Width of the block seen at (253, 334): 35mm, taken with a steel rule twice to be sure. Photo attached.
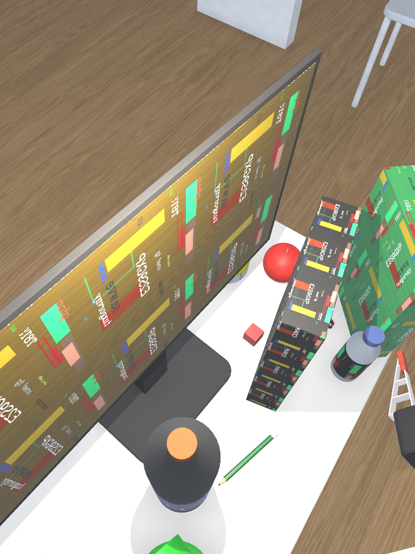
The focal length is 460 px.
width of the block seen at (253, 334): 35mm.
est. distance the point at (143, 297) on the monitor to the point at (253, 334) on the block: 468mm.
